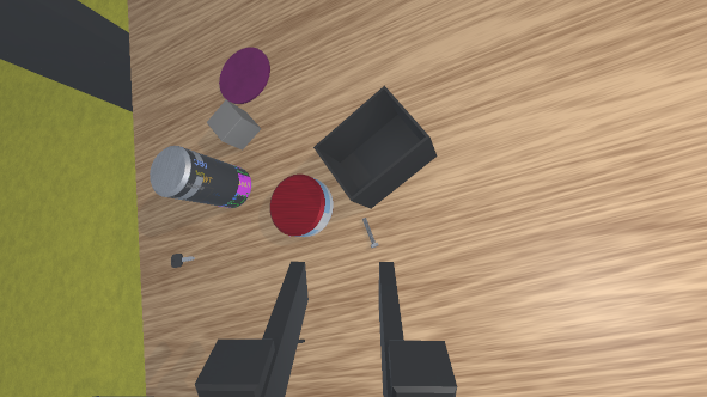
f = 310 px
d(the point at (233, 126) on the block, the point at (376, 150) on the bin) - 215 mm.
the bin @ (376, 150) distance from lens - 429 mm.
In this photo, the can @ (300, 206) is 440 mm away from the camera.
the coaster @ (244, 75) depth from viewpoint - 556 mm.
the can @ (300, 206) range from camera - 440 mm.
